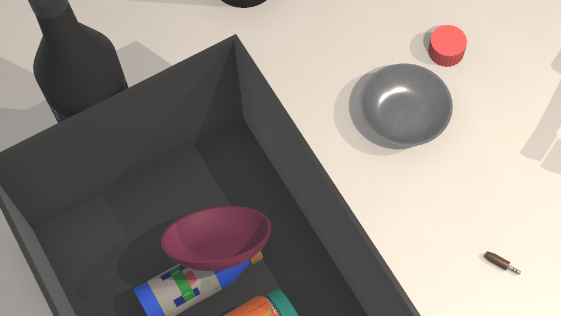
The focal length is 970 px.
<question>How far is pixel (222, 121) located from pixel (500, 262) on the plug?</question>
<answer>Just about 32.5cm.</answer>
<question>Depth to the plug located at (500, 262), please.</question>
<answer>98.6cm.</answer>
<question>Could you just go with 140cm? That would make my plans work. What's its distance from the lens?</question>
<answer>98.6cm from the camera.</answer>
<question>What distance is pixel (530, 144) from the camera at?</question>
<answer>104.8cm.</answer>
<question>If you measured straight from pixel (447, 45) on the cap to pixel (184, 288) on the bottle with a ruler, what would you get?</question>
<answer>My estimate is 39.5cm.</answer>
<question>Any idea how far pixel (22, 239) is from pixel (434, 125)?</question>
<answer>Roughly 45.1cm.</answer>
